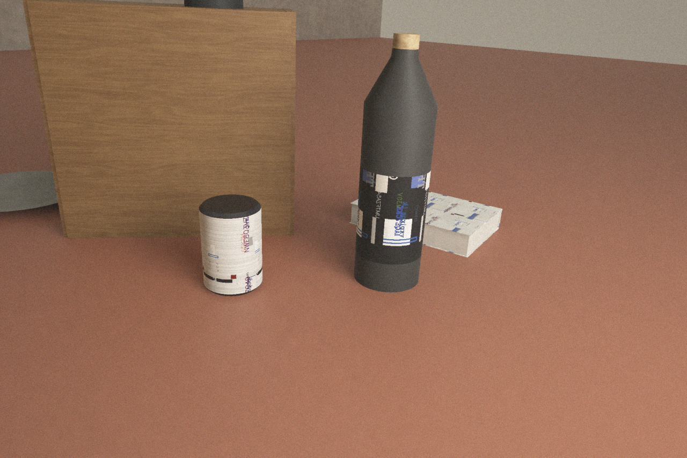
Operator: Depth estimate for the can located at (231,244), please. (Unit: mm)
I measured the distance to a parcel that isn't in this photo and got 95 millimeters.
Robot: 629
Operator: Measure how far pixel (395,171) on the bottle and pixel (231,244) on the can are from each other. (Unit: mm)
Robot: 210
